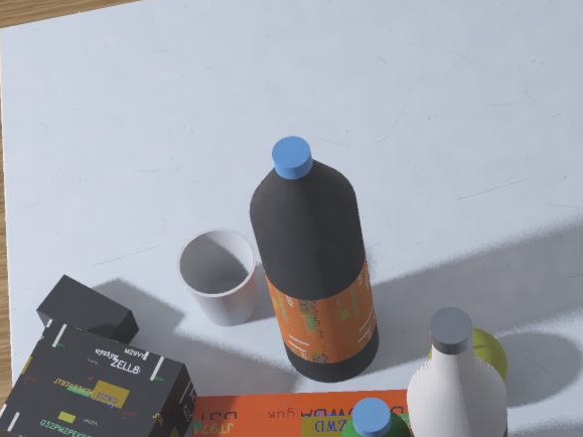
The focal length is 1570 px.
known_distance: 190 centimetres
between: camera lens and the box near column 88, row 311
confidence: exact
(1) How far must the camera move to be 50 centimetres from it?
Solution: Going by the figure you gave, it's 140 centimetres.
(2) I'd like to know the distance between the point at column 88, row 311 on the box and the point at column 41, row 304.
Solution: It comes to 6 centimetres.
